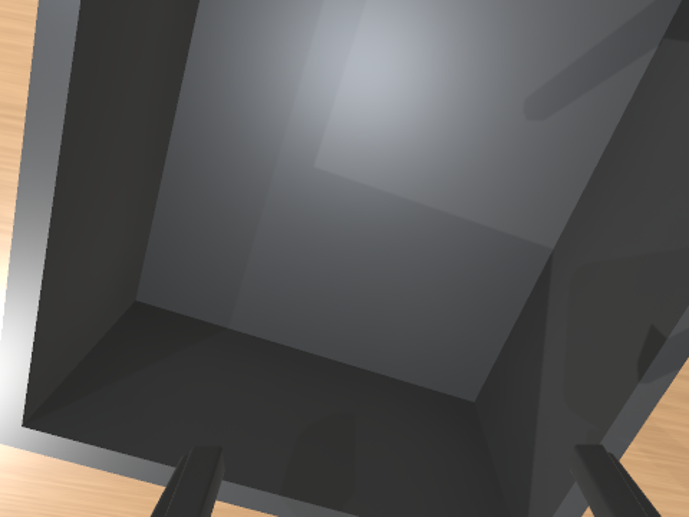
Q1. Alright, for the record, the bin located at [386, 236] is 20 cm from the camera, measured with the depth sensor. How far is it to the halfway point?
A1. 10 cm.

